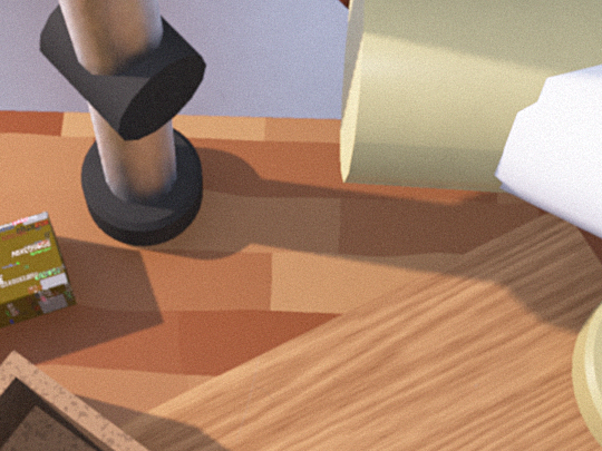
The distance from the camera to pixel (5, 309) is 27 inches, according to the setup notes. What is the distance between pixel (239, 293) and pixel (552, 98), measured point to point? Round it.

around 12 inches

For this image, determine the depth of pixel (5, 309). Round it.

27 inches

